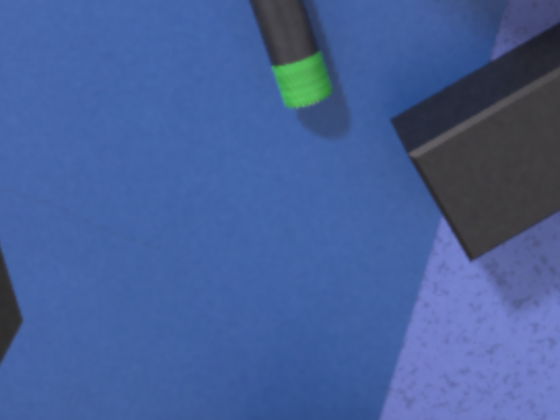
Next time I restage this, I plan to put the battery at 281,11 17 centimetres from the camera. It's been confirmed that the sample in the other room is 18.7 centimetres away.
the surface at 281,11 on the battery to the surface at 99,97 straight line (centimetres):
5.9
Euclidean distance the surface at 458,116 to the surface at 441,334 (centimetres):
8.8
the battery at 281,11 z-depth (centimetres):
21.9
